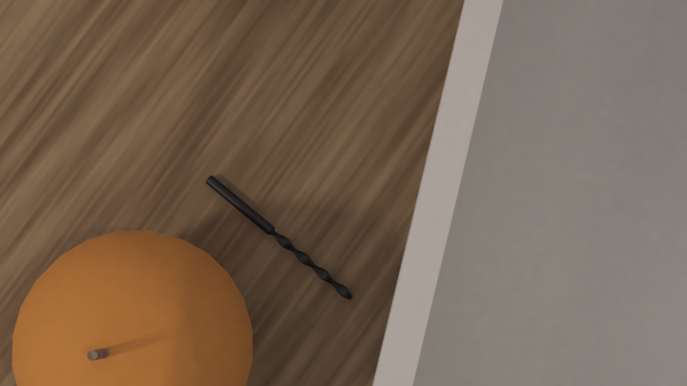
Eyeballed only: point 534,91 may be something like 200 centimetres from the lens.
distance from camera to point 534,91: 31 centimetres
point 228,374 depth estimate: 26 centimetres
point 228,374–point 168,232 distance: 7 centimetres
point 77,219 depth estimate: 32 centimetres
